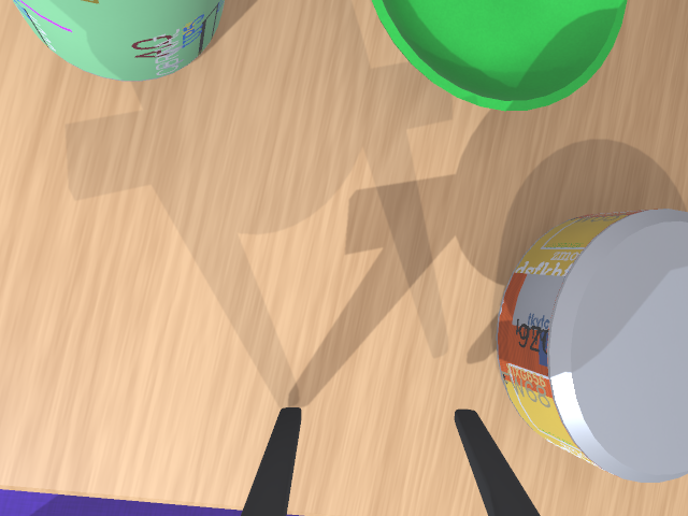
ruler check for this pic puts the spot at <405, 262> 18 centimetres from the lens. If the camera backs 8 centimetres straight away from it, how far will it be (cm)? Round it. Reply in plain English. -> That comes to 26 centimetres.
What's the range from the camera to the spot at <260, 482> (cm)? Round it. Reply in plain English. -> The spot at <260, 482> has a depth from the camera of 12 centimetres.
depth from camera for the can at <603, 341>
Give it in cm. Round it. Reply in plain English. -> The camera depth at the can at <603, 341> is 16 centimetres.
